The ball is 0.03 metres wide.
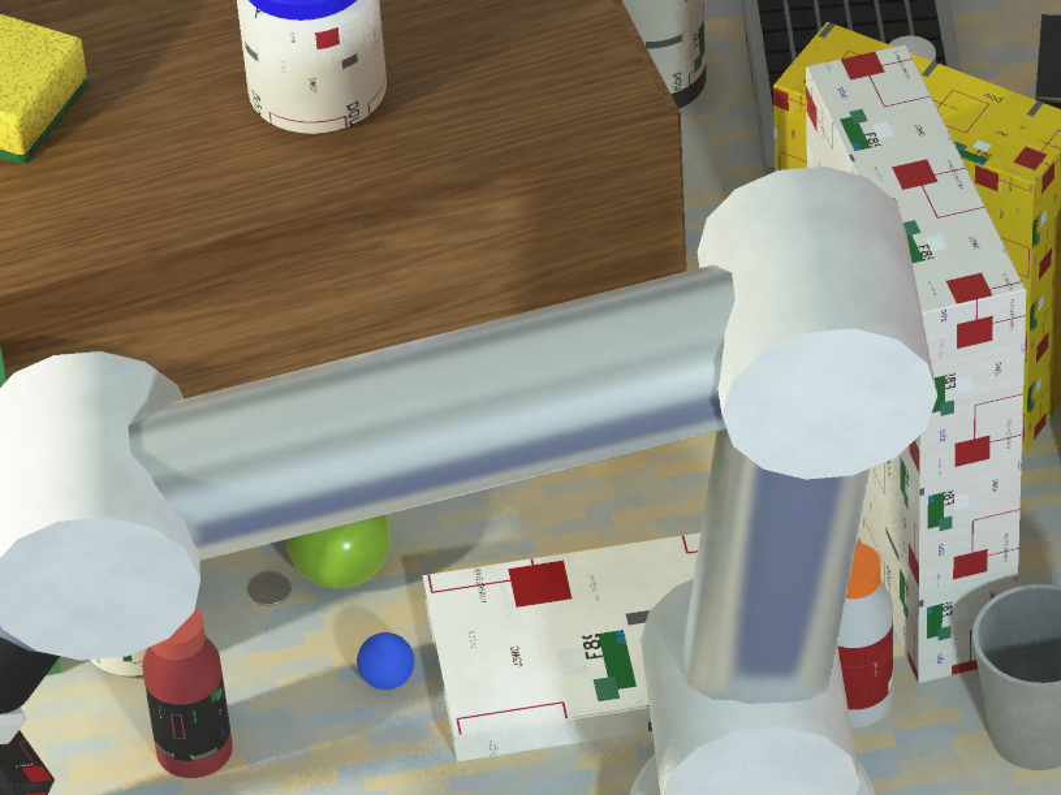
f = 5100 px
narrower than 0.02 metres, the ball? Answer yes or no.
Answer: No
